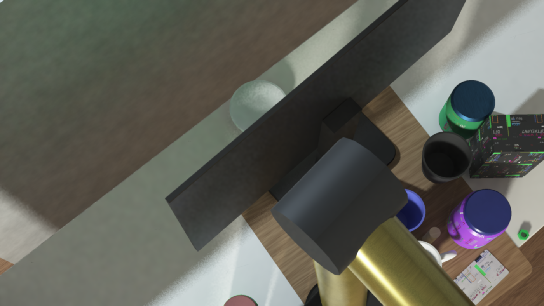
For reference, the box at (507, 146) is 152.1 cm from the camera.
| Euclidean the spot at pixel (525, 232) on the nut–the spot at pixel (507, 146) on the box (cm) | 24.6 |
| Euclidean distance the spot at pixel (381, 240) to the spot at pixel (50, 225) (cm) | 161.9 |
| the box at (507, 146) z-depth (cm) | 152.1 |
